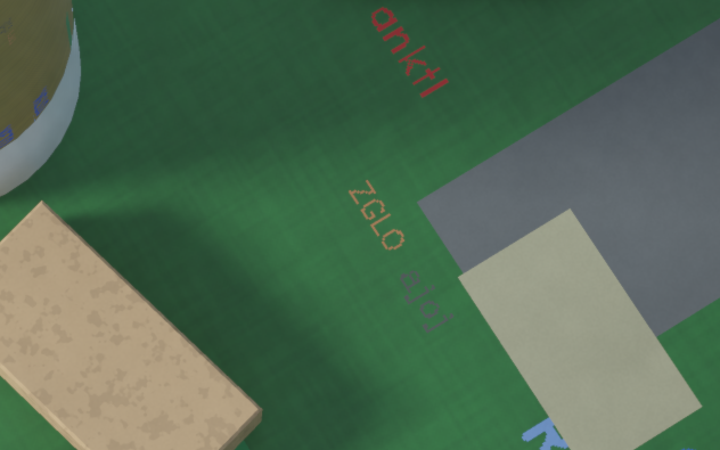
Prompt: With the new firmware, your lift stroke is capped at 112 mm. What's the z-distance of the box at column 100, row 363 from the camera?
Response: 644 mm

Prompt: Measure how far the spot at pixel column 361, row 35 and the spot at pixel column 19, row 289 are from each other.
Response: 115 mm

